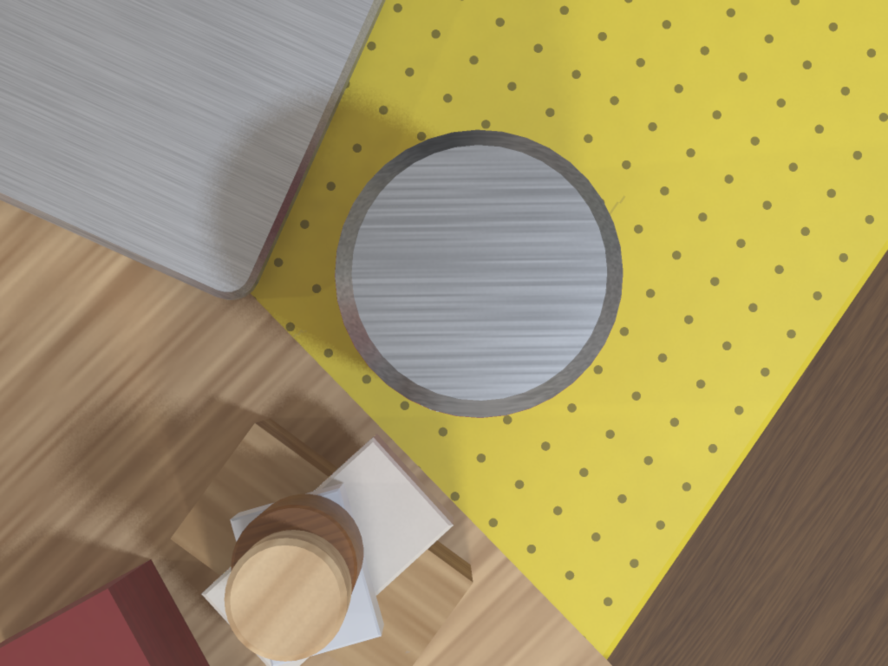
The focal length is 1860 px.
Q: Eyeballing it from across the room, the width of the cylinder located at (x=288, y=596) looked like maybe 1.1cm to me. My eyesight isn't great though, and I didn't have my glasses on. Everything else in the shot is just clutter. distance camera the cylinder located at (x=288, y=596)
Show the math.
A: Physical size ≈ 2.8 cm
Edge pixels: (242, 643), (336, 549)
Size in pixels = √((336 − 242)² + (643 − 549)²) = 133 px
Distance from the camera = focal length × physical size ÷ size in pixels = 1860 × 2.8 ÷ 133 = 39.2 cm
